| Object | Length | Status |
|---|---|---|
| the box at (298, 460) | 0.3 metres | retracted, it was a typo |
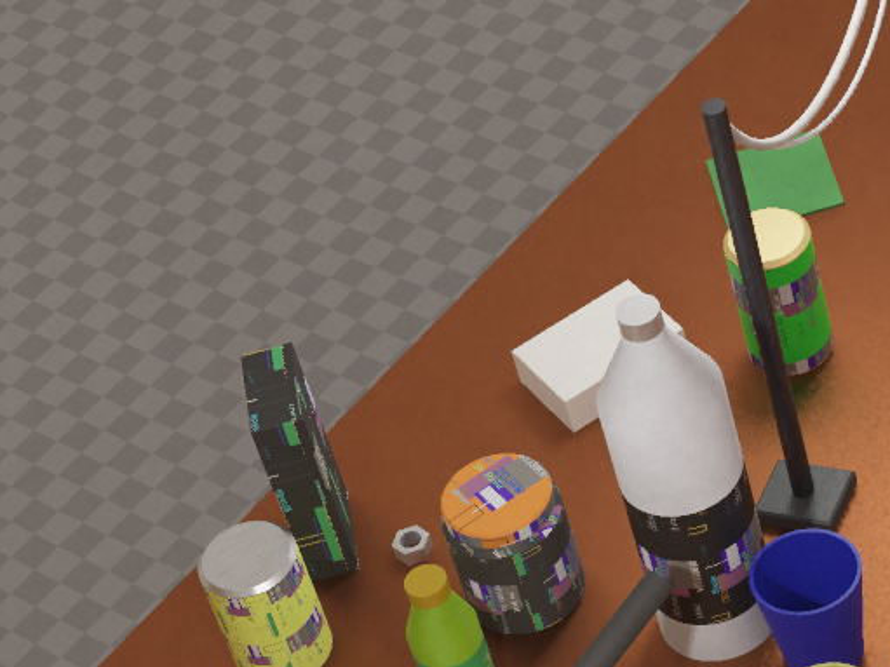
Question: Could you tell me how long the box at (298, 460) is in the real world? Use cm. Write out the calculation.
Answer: Depth: about 262.3 cm
Edge pixels: (258, 351), (340, 573)
Apparent size = sqrt((340 - 258)^2 + (573 - 351)^2) = 237 px
Focal length: about 3530 px
True size = depth * apparent size / focal length = 262.3 * 237 / 3530 = 17.6 cm
